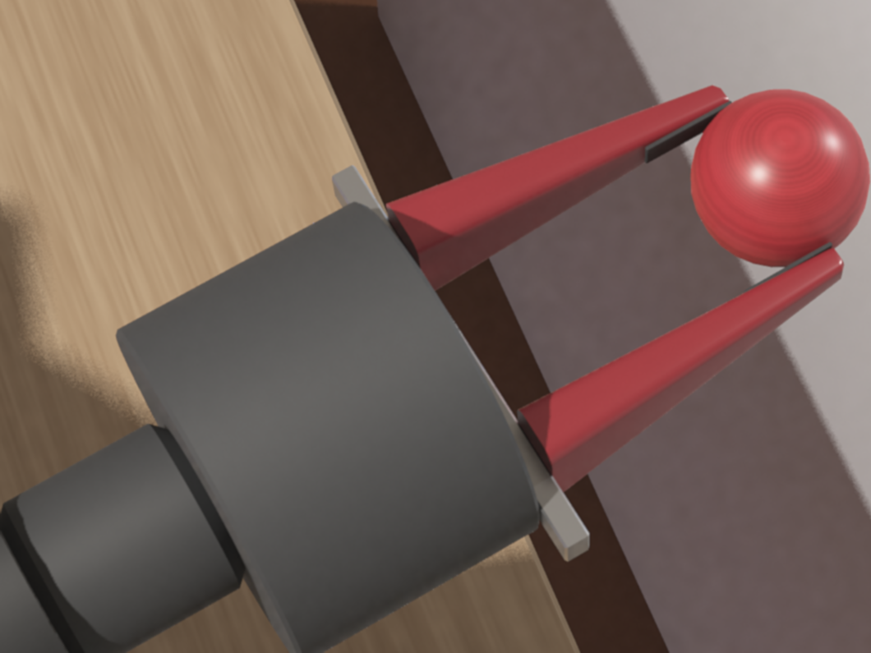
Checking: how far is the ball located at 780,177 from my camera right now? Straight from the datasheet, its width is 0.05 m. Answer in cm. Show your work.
Real size = 5.0 cm, as given
Endpoints: (696, 207), (862, 144)
Apparent size = √((862 - 696)² + (207 - 144)²) = 178 px
Focal length ≈ 2640 px
Distance = focal length · real size / apparent size = 2640 · 5.0 / 178 = 74.2 cm
